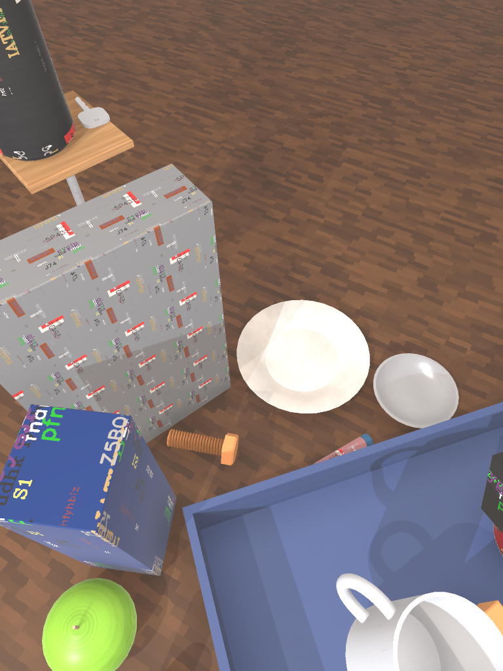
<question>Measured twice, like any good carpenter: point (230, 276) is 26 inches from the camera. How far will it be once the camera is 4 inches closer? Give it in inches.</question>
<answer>22 inches</answer>
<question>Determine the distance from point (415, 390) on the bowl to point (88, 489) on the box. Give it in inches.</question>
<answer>About 16 inches</answer>
